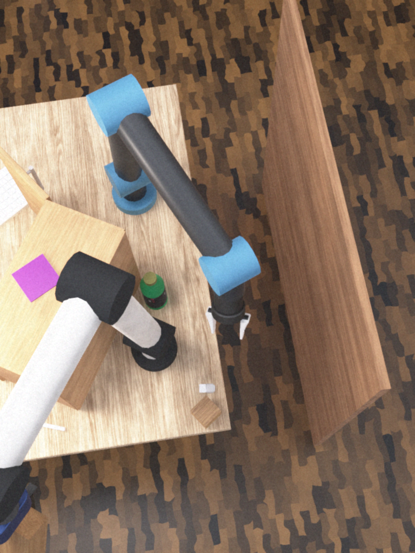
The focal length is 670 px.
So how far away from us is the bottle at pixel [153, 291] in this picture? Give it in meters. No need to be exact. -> 1.6 m
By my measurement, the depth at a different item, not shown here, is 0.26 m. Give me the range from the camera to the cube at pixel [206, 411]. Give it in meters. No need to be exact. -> 1.5 m
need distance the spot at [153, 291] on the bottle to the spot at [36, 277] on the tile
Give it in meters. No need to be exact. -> 0.3 m
